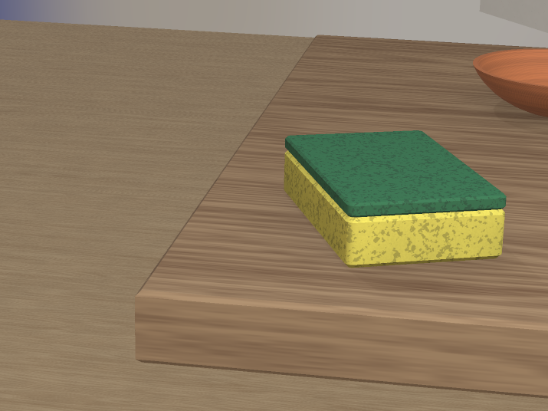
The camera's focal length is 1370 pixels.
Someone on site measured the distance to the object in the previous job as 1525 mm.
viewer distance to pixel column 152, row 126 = 3961 mm
